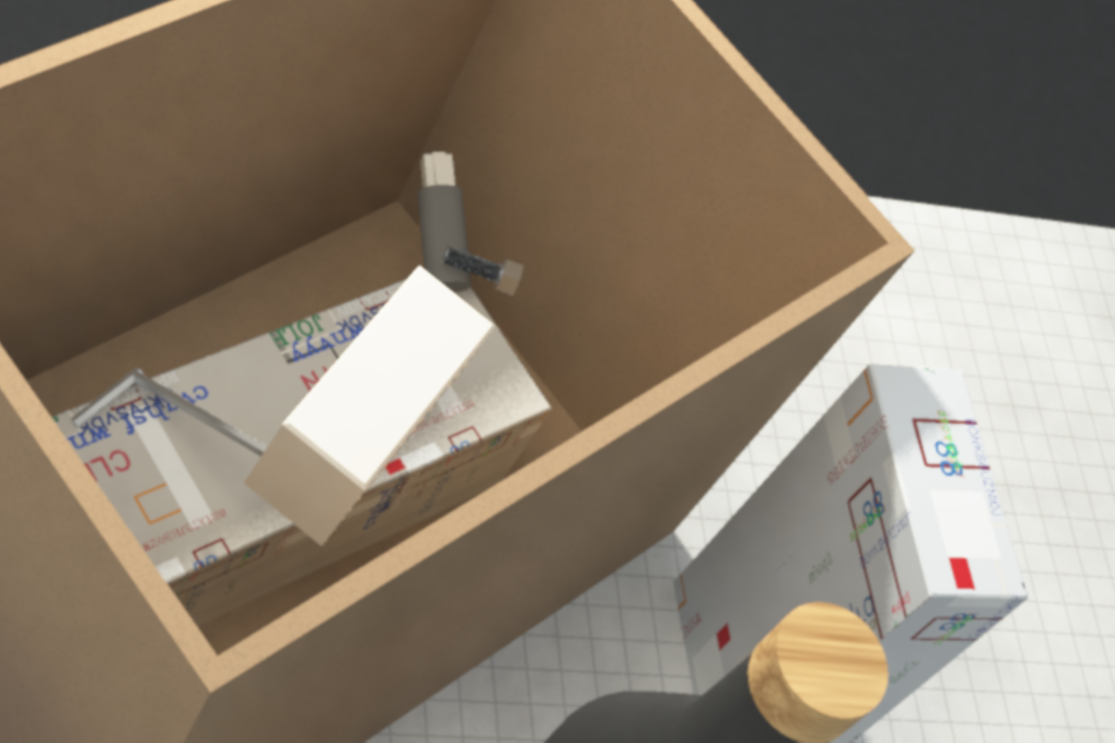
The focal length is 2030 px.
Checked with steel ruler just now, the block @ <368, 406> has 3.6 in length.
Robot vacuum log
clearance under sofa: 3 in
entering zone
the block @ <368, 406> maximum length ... 3.6 in
